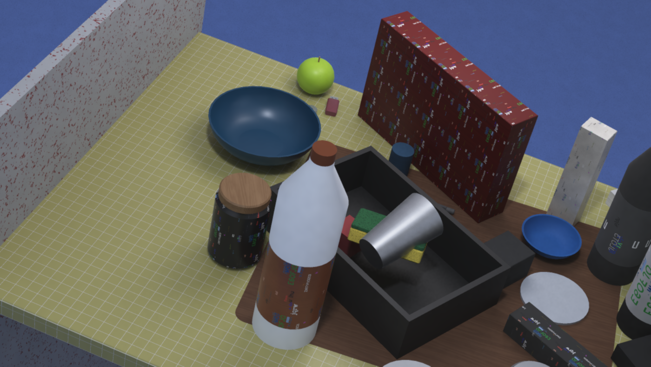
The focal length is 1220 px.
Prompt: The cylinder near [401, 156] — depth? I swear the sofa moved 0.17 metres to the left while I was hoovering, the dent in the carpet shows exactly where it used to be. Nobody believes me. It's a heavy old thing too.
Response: 1.9 metres

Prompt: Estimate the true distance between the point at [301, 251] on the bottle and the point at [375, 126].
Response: 0.55 metres

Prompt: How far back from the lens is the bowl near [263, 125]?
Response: 1.97 metres

